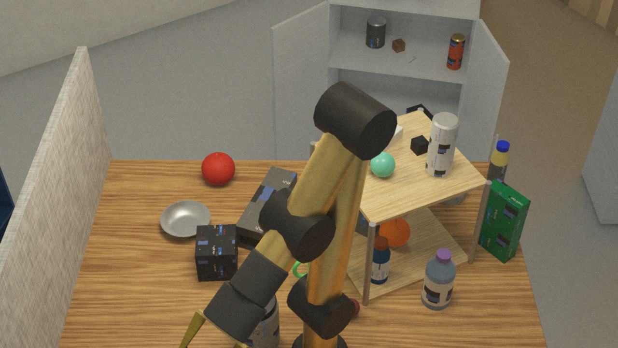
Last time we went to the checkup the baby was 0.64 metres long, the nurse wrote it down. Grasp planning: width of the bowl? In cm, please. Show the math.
Distance from the camera ≈ 178.0 cm
Endpoints: (160, 218), (210, 218)
Span in the image = 210 - 160 = 50 px
Focal length ≈ 770 px
Actual span = distance from the camera · span in the image / focal length = 178.0 · 50 / 770 = 11.6 cm
